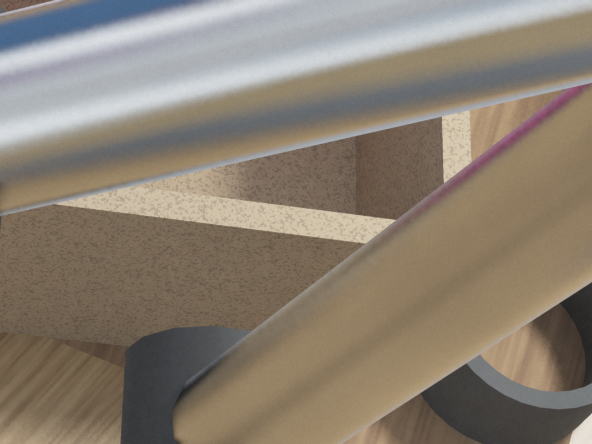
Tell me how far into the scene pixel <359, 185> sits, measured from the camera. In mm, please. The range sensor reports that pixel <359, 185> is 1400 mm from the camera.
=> 1400 mm
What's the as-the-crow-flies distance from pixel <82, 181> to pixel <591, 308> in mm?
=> ~690 mm
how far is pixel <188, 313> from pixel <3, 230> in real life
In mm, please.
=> ~133 mm
